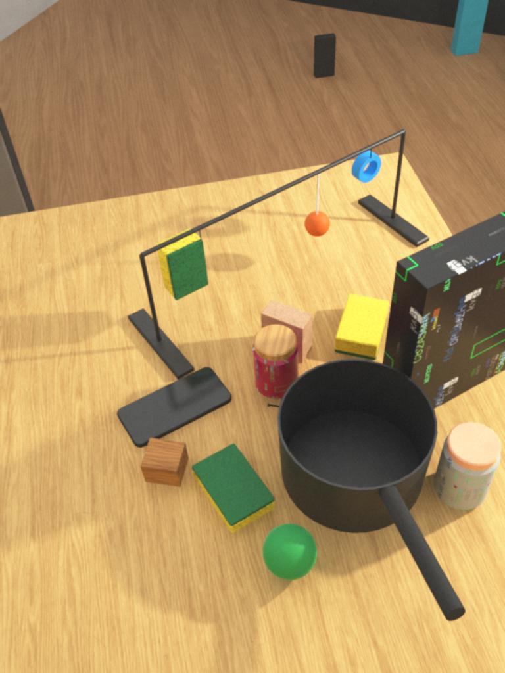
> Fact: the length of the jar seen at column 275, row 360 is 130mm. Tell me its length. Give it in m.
0.13 metres
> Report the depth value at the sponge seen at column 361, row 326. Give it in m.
1.307 metres
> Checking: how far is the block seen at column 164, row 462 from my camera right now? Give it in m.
1.127 metres
